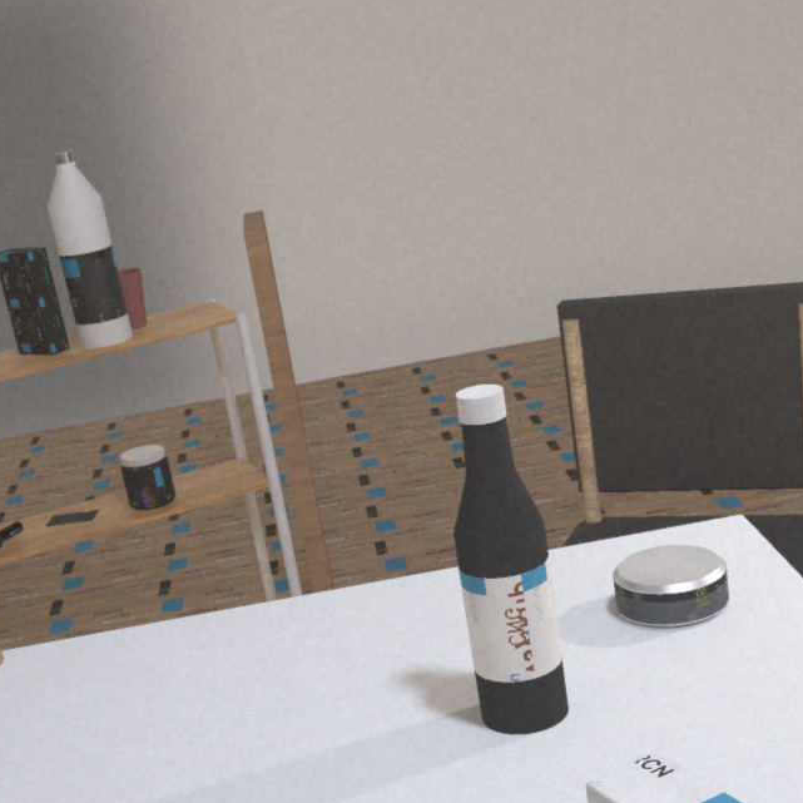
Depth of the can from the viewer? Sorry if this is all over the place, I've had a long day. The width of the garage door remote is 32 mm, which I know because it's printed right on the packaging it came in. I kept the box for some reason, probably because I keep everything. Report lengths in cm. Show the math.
True span ≈ 8.2 cm
Endpoints: (615, 591), (726, 581)
Apparent span = √((726 − 615)² + (591 − 581)²) = 111 px
Focal length ≈ 1470 px
Distance from the camera = focal length × true span / apparent span = 1470 × 8.2 / 111 = 108.6 cm
